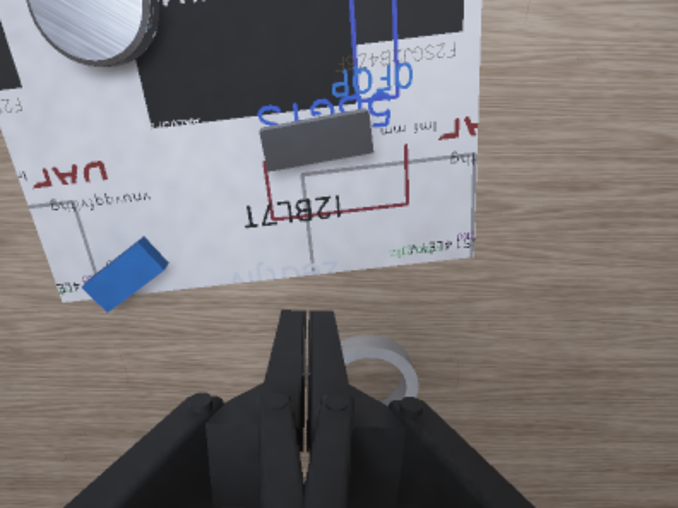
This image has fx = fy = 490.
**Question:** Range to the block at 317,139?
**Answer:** 0.391 m.

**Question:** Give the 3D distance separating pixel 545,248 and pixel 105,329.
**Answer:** 0.427 m.

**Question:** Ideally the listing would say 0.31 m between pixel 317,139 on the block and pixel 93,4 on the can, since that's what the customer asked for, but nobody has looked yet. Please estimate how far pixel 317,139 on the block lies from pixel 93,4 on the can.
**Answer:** 0.181 m.

